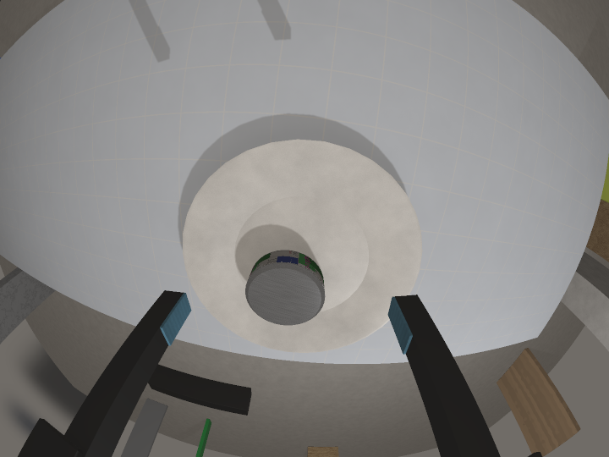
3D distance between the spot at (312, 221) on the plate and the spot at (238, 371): 1626 mm
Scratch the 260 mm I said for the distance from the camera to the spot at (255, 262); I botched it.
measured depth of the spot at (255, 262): 263 mm
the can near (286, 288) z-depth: 232 mm
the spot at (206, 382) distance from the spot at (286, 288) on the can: 1835 mm
